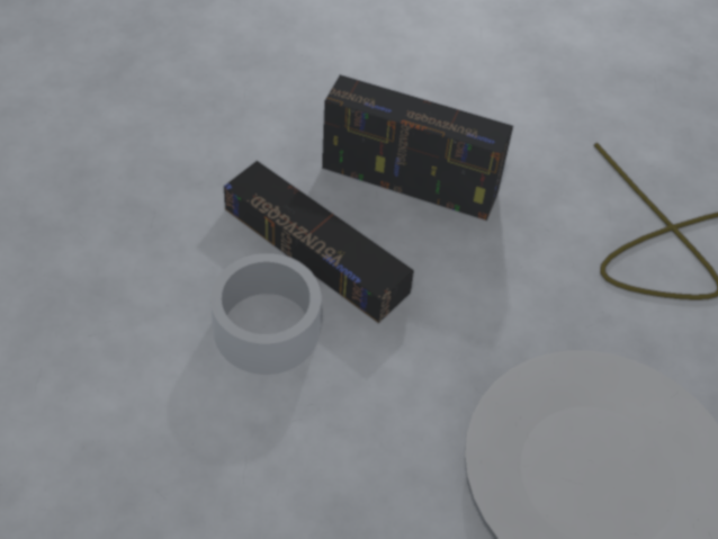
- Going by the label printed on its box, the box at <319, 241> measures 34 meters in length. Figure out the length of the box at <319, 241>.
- I think there's been a mix-up: it looks like 0.199 meters, not 34 meters.
